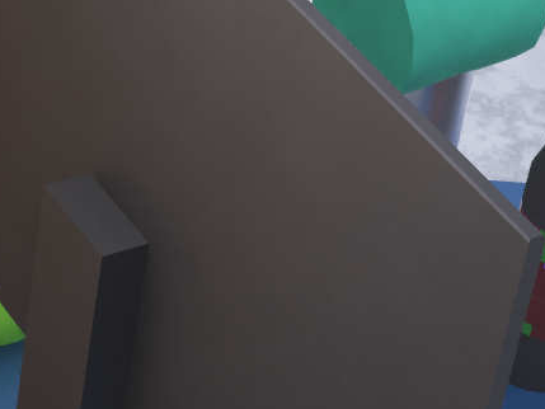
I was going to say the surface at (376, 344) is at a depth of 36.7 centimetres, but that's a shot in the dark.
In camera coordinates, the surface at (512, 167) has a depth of 313.1 centimetres.
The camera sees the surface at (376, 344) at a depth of 116.8 centimetres.
